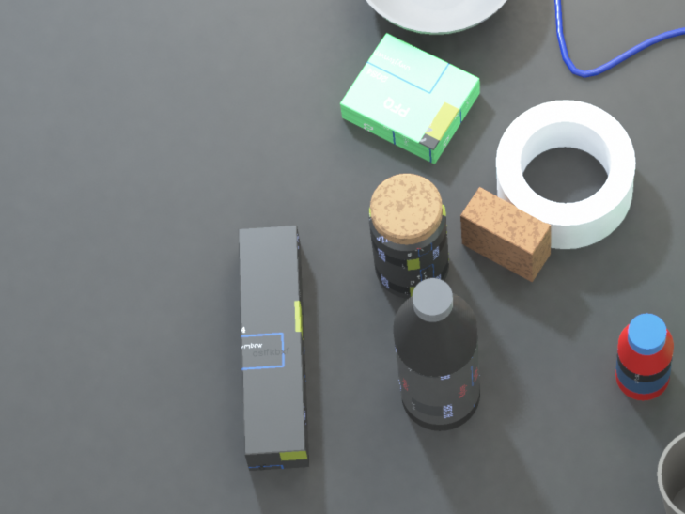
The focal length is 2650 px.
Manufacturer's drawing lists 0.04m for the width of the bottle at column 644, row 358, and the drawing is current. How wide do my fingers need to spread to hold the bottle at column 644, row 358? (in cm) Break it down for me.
Physical size = 4.0 cm, as given
So the width is 4.0 cm.
